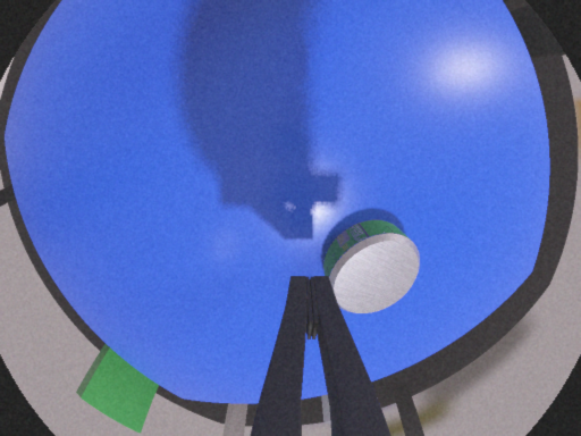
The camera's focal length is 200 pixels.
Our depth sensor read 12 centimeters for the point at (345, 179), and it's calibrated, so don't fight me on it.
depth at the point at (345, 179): 12 centimeters
